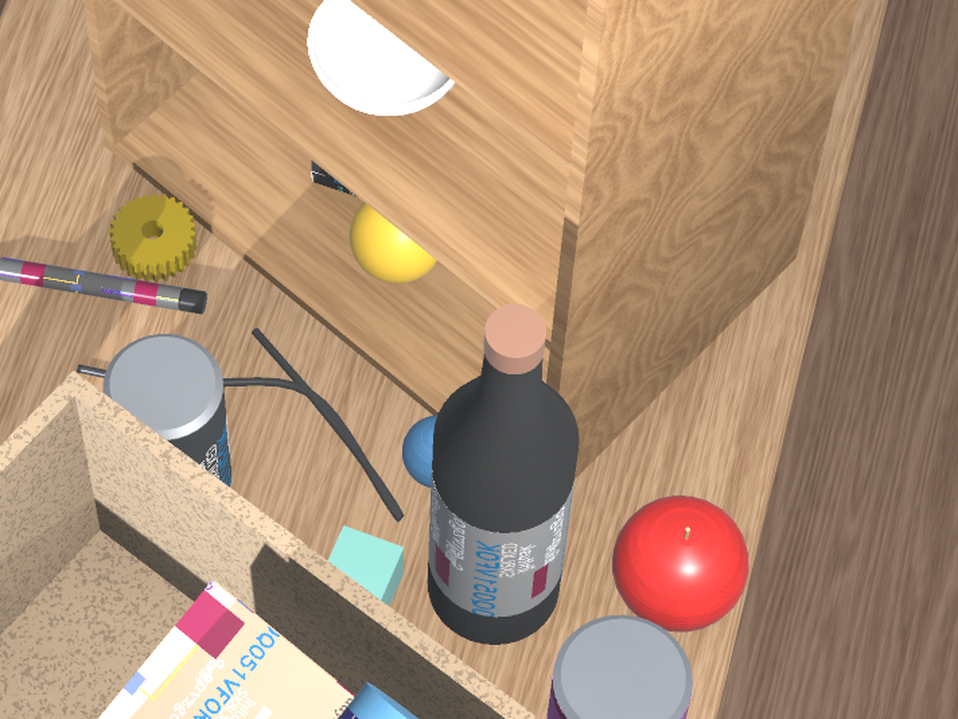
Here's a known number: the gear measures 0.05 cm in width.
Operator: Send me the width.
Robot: I think there's been a mix-up: it looks like 0.05 m, not 0.05 cm.
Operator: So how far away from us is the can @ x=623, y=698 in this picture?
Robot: 1.6 m
